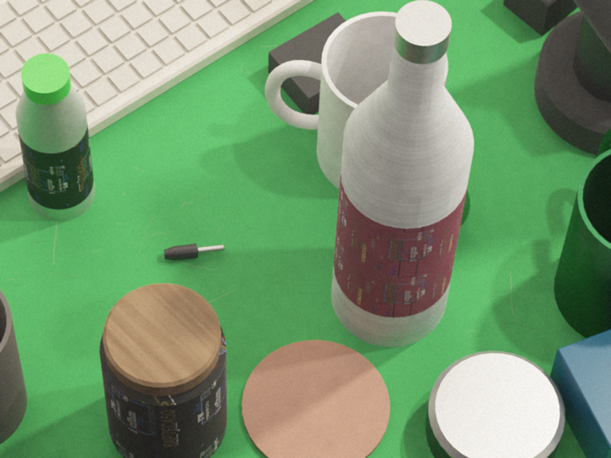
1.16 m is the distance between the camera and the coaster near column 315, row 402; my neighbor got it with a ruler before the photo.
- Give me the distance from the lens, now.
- 1.16 m
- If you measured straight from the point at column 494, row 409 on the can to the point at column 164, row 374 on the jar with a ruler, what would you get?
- 0.19 m
